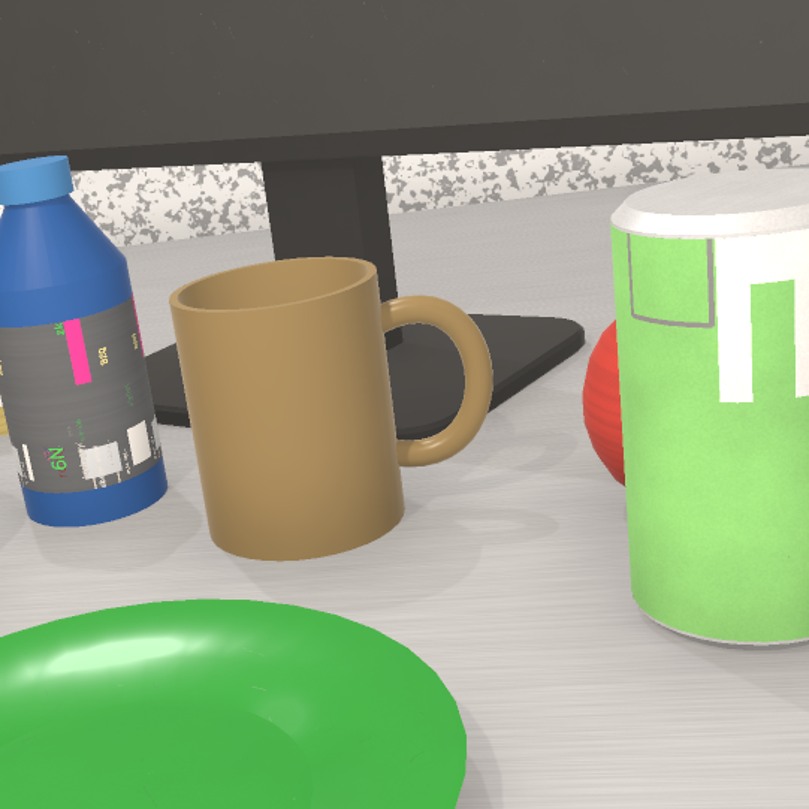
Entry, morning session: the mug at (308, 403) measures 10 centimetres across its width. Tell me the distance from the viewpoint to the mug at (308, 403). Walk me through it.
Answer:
Physical span ≈ 10.0 cm (your figure)
Edges: (192, 427), (493, 374)
Apparent span = √((493 - 192)² + (427 - 374)²) = 306 px
Focal length ≈ 1300 px
Depth = focal length · physical span / apparent span = 1300 · 10.0 / 306 = 42.5 cm
